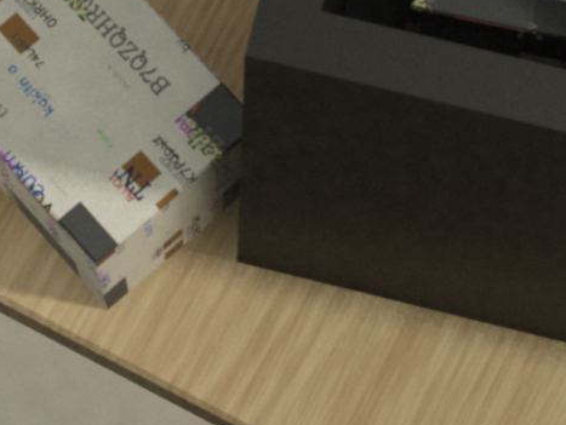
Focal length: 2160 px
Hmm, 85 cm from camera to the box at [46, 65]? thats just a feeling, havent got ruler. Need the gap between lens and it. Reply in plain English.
61.7 cm or so.

